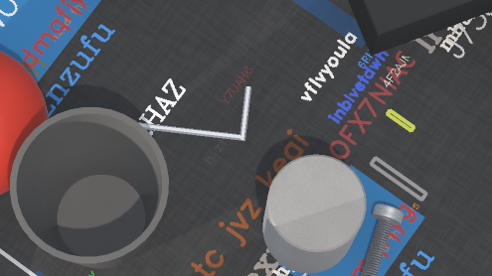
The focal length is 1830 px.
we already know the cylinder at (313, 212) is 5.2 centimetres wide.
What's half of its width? 2.6 centimetres
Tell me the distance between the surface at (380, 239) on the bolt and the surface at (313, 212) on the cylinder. ~8.8 centimetres
